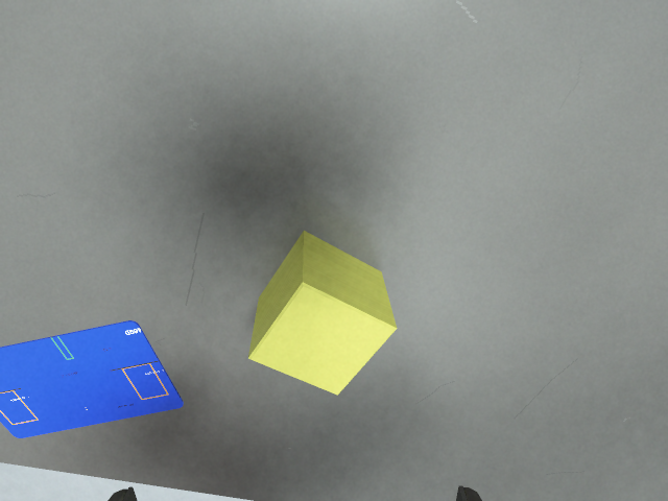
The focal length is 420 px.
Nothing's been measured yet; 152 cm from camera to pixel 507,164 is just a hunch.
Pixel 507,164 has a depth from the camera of 15 cm.
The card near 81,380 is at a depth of 19 cm.
